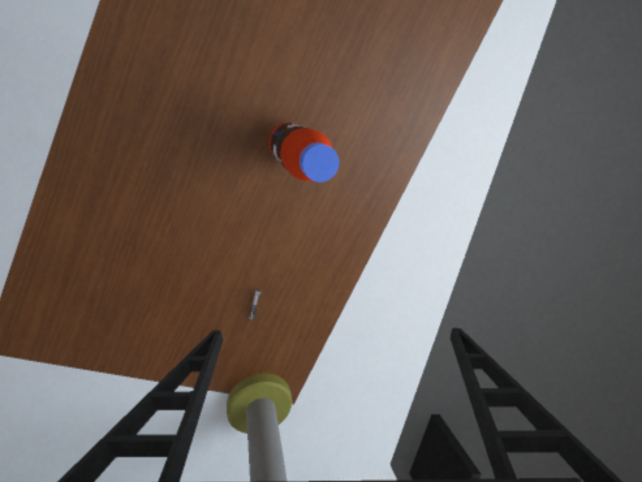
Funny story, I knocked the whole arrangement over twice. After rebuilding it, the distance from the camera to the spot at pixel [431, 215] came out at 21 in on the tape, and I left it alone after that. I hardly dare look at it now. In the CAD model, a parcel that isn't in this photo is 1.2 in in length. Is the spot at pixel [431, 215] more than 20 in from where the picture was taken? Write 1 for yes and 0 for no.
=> 1
